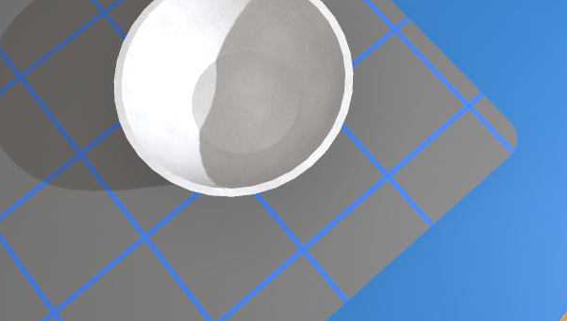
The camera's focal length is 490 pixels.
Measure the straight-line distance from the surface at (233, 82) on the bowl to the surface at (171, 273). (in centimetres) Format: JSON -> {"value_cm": 8.7}
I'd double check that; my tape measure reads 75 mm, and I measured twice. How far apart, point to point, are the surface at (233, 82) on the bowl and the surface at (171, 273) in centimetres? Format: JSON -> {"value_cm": 7.5}
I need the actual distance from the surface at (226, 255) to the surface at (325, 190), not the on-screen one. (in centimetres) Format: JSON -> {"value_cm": 4.3}
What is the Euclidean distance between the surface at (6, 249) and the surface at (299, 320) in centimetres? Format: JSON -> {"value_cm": 11.2}
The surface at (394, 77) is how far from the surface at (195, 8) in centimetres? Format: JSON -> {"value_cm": 7.9}
